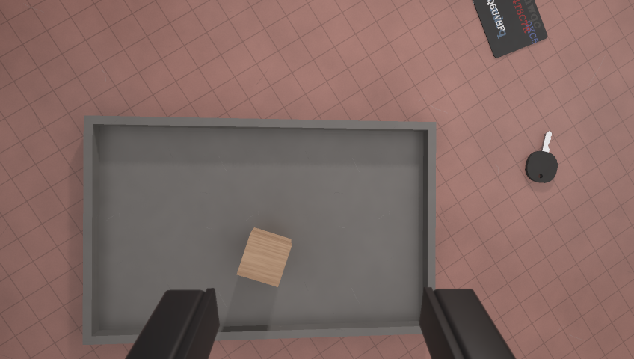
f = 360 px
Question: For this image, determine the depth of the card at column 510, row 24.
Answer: 318 millimetres.

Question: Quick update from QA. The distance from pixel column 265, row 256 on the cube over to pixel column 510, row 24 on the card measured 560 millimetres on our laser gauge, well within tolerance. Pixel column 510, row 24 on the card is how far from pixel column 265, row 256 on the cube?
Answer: 560 millimetres.

